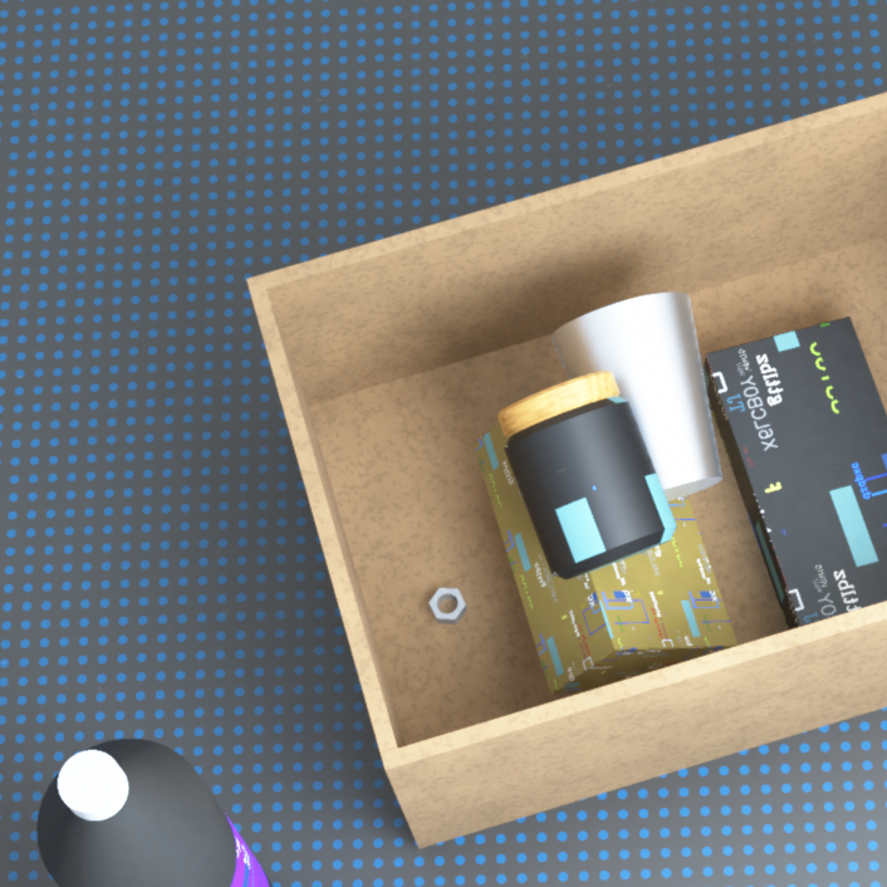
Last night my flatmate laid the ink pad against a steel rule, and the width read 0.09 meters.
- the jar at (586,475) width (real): 0.07 meters
